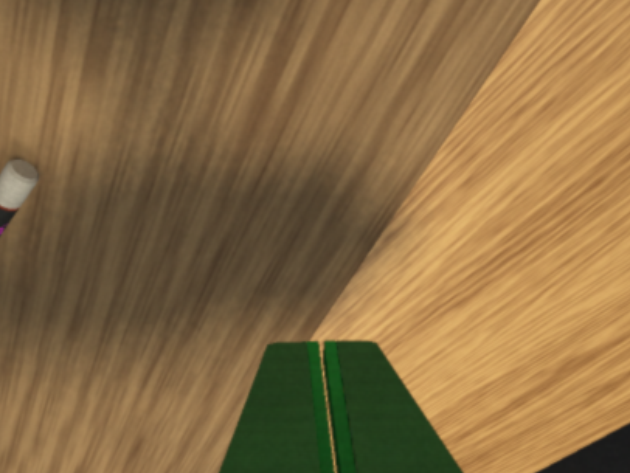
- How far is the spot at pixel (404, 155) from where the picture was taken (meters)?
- approx. 0.166 metres
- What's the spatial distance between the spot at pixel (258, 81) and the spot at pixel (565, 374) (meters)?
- approx. 0.176 metres
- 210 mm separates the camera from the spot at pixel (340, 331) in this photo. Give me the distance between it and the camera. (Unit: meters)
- 0.21 metres
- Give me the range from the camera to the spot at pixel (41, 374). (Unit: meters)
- approx. 0.211 metres
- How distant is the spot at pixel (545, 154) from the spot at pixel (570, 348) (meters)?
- approx. 0.093 metres
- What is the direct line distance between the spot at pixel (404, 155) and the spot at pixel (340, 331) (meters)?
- approx. 0.076 metres
